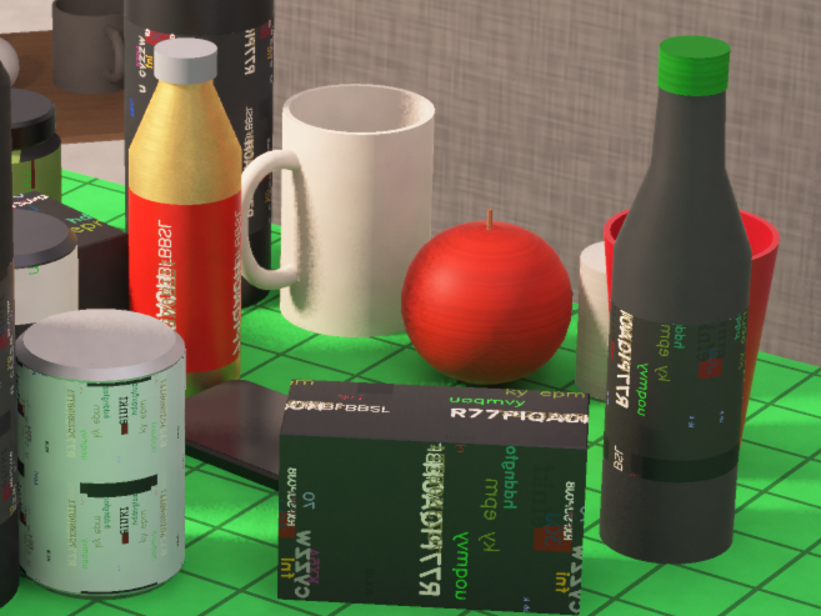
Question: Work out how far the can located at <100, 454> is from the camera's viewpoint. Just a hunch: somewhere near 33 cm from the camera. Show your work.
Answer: Physical size ≈ 7.2 cm
Opposite edges: (18, 454), (184, 454)
Apparent size = 184 - 18 = 166 px
Focal length ≈ 3800 px
Depth = focal length * physical size / apparent size = 3800 * 7.2 / 166 = 164.8 cm
